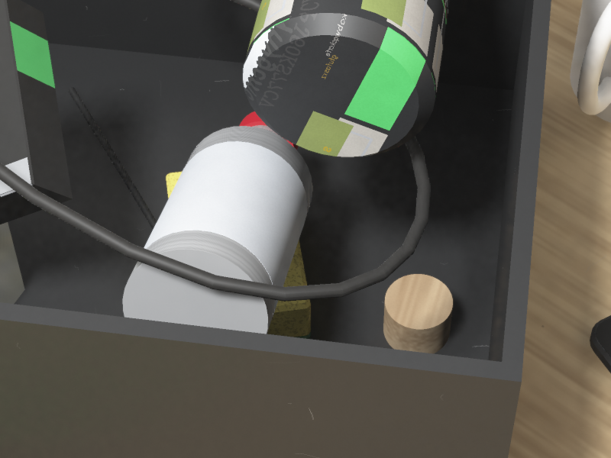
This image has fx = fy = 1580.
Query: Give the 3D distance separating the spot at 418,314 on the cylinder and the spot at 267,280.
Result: approx. 12.3 cm
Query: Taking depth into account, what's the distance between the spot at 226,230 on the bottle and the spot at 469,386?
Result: approx. 13.4 cm
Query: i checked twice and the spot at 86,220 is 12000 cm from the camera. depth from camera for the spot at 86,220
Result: It looks closer to 61.8 cm, so I'd double-check that 12000 cm.
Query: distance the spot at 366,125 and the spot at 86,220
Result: approx. 11.9 cm
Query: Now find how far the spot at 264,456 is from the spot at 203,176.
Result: approx. 13 cm
